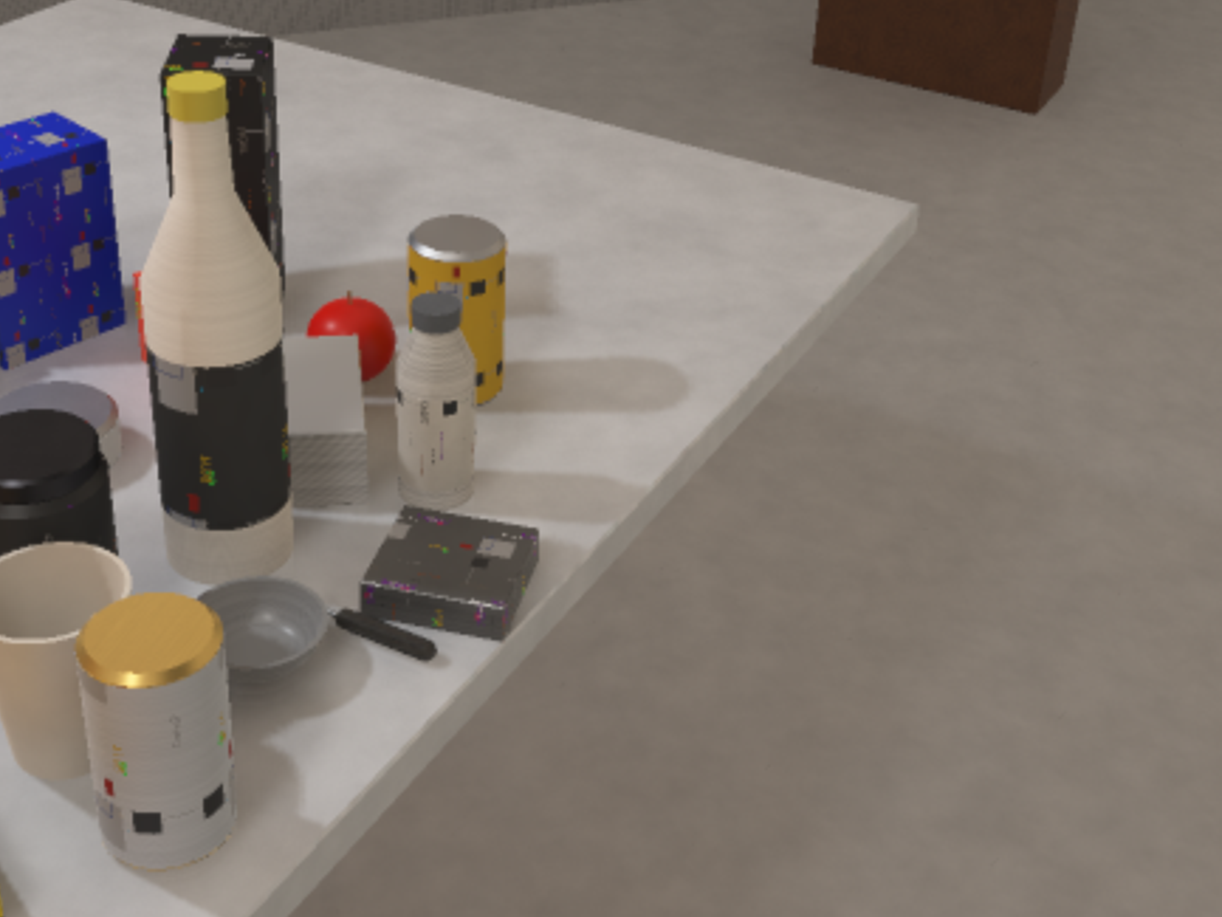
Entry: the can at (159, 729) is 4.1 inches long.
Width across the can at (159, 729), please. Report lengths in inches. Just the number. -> 2
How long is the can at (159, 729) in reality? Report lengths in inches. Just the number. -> 4.1
